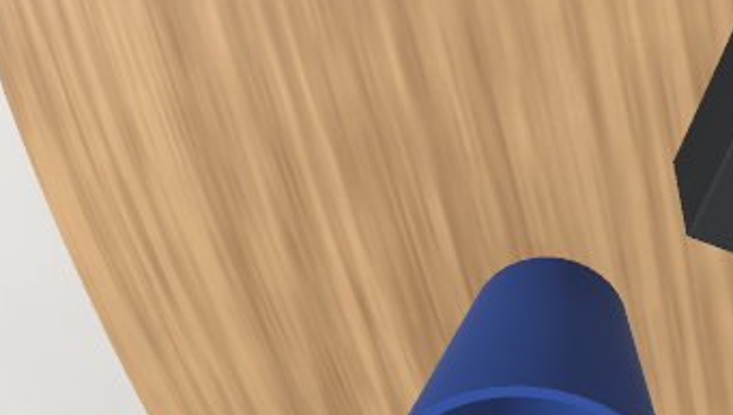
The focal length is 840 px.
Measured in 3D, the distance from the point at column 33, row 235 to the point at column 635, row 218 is 23cm.
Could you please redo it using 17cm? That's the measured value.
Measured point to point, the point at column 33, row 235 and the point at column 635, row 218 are 17cm apart.
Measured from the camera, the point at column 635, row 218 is 19cm away.
